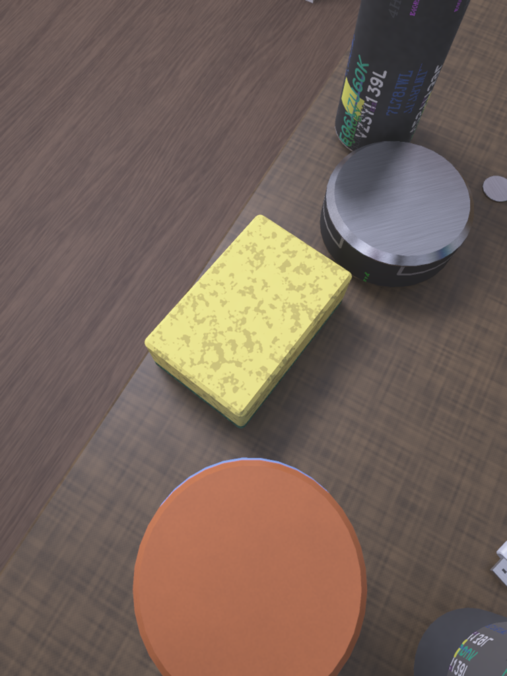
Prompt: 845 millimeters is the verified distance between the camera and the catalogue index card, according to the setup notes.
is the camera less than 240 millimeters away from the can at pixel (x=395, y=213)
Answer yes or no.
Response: no

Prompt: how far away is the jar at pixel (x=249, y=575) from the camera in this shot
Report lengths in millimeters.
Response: 140 millimeters

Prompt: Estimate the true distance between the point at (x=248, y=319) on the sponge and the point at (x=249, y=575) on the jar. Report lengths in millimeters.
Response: 143 millimeters

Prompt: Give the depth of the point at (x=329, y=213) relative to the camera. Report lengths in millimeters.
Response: 289 millimeters

